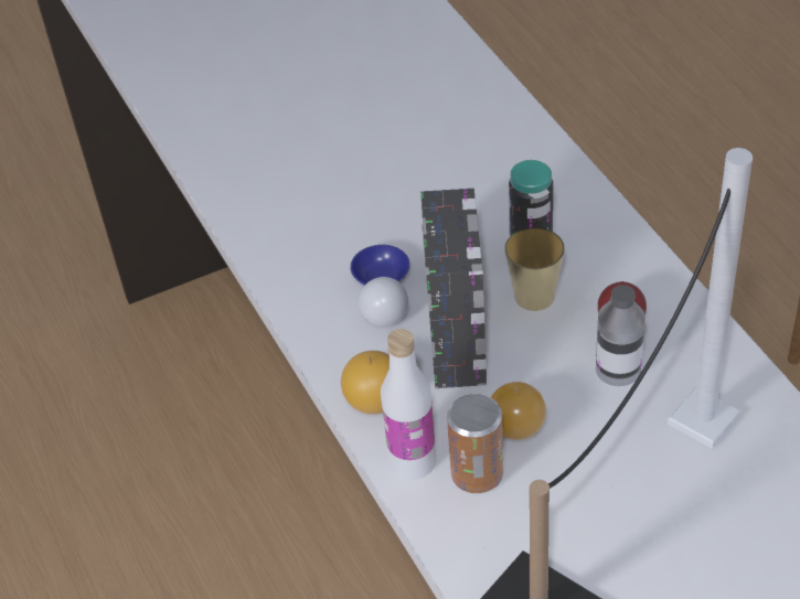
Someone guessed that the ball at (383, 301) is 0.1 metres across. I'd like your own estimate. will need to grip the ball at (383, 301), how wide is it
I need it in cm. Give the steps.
Distance from the camera ≈ 202.8 cm
Endpoints: (359, 301), (407, 301)
Size in pixels = 407 − 359 = 48 px
Focal length ≈ 1520 px
Physical size = distance from the camera × size in pixels ÷ focal length = 202.8 × 48 ÷ 1520 = 6.4 cm
